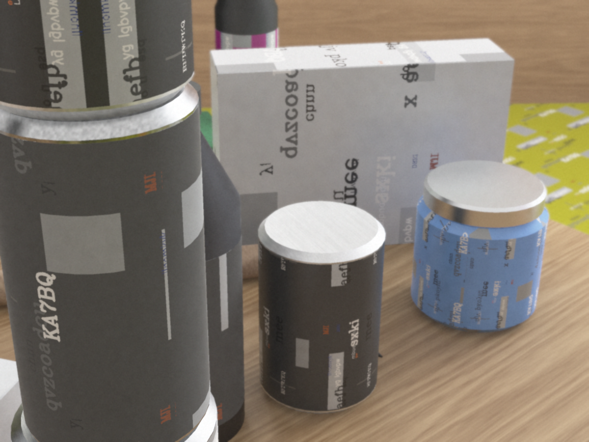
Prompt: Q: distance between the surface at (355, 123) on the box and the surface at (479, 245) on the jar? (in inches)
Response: Around 5.9 inches.

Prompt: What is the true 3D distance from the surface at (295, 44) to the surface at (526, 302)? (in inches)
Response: Around 119.3 inches.

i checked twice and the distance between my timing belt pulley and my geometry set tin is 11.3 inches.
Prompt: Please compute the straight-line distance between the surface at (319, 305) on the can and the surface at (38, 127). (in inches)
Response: Around 11.5 inches.

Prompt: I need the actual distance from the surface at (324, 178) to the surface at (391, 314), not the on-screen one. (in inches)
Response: Around 4.8 inches.

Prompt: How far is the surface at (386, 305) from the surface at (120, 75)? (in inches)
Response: Around 17.8 inches.

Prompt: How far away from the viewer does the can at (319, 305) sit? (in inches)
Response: Around 21.2 inches.

